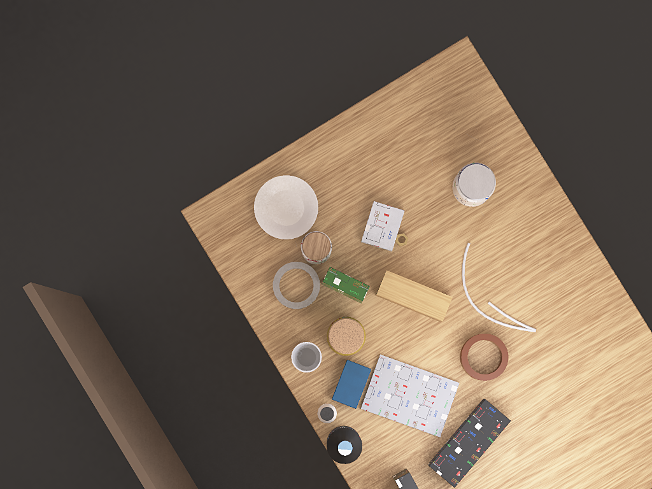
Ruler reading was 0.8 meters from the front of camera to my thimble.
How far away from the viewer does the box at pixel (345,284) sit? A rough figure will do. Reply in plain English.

The distance between the lens and the box at pixel (345,284) is 4.5 meters.

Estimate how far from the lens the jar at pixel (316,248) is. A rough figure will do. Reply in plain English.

The jar at pixel (316,248) has a depth from the camera of 4.6 meters.

